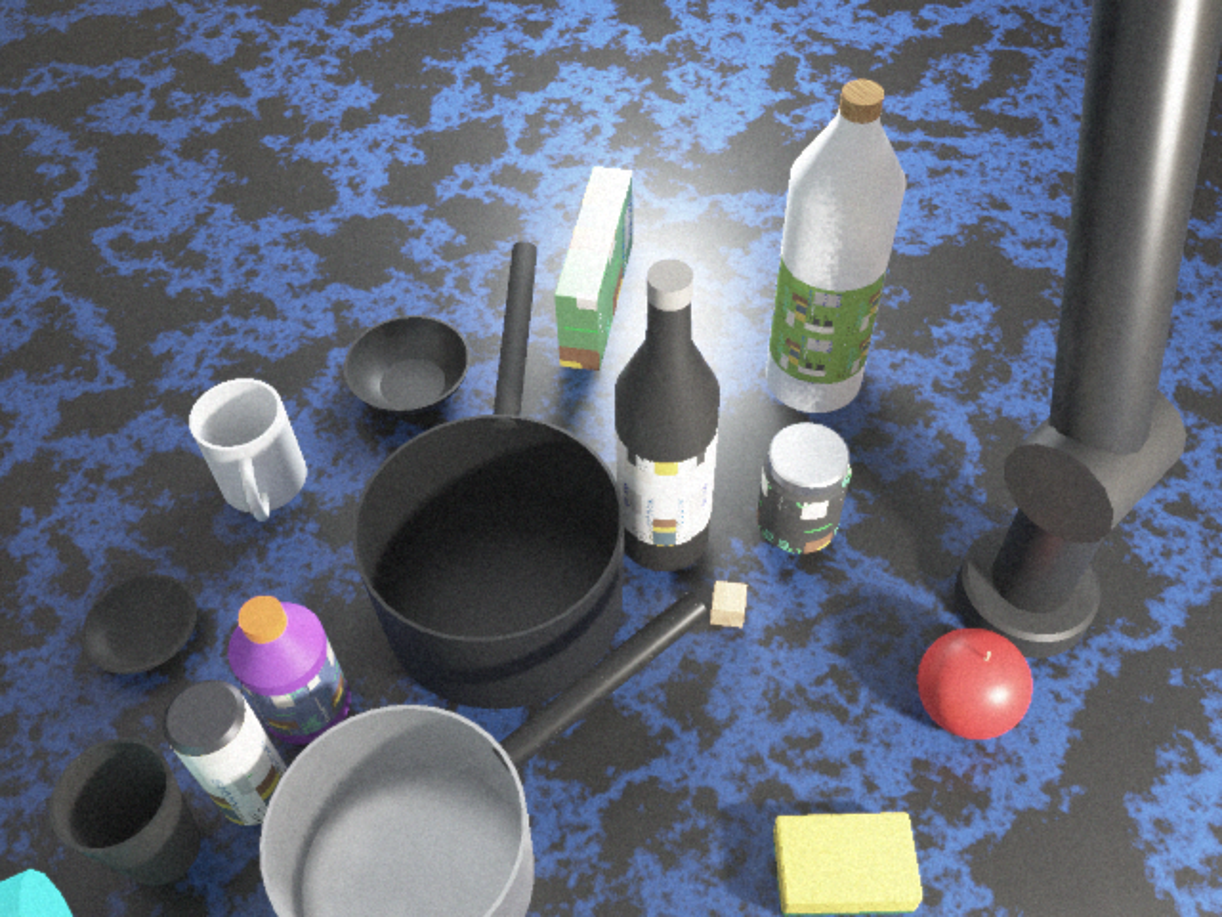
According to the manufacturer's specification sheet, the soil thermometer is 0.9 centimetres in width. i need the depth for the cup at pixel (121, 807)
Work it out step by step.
True size ≈ 10.5 cm
Endpoints: (64, 772), (199, 840)
Apparent size = √((199 - 64)² + (840 - 772)²) = 151 px
Focal length ≈ 1190 px
Distance = focal length · true size / apparent size = 1190 · 10.5 / 151 = 82.7 cm
